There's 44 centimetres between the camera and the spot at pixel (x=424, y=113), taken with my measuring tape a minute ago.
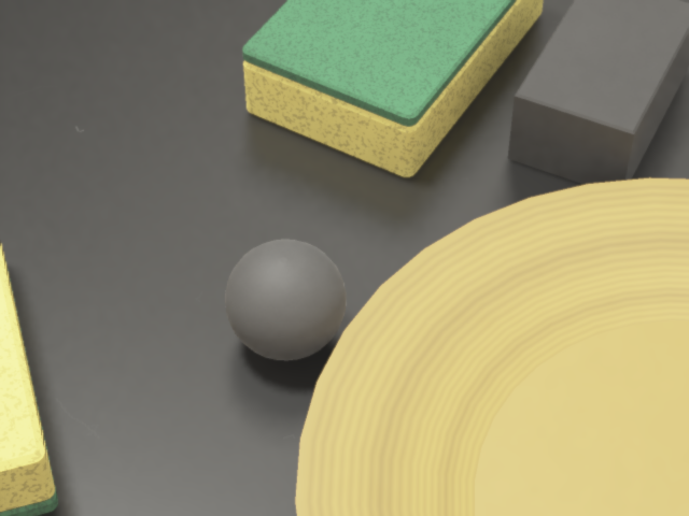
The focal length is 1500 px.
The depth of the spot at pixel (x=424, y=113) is 44 centimetres.
